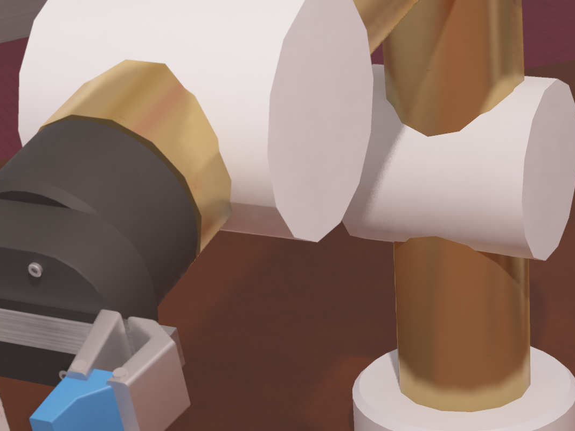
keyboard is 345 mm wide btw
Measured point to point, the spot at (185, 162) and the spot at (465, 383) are 411 mm apart.
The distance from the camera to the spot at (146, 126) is 673 mm.
